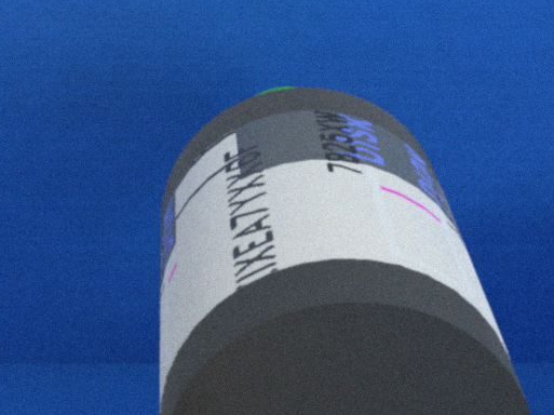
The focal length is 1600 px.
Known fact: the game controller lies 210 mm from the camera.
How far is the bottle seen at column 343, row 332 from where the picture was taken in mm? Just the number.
245
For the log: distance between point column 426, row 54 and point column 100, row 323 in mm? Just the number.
123
